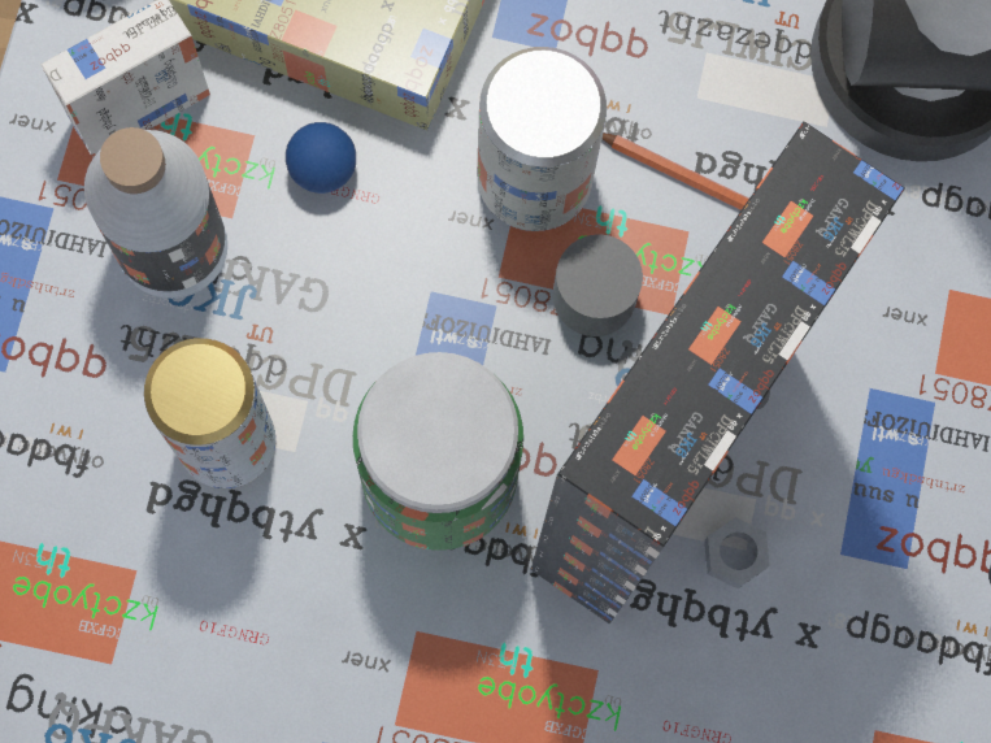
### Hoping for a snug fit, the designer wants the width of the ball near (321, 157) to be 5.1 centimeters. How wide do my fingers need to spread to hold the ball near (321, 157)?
Maybe 3.8 centimeters.

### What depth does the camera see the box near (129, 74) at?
I'd estimate 107.9 centimeters.

